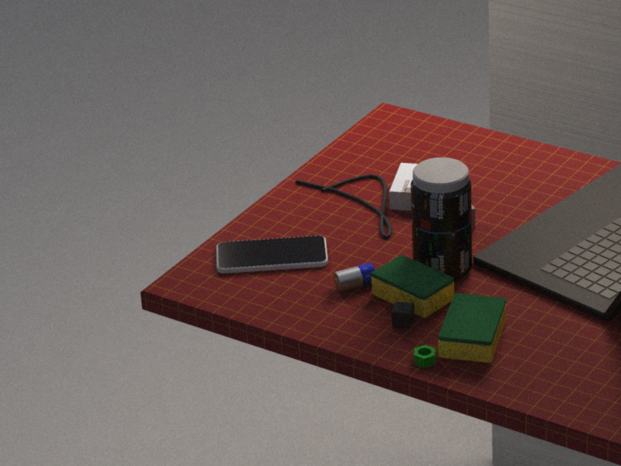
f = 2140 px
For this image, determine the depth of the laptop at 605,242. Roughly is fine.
about 2.8m
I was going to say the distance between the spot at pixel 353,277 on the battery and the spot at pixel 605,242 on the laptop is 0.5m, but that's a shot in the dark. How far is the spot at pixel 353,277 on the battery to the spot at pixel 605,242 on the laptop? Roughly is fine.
about 0.3m
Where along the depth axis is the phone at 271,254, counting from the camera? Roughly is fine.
about 2.8m
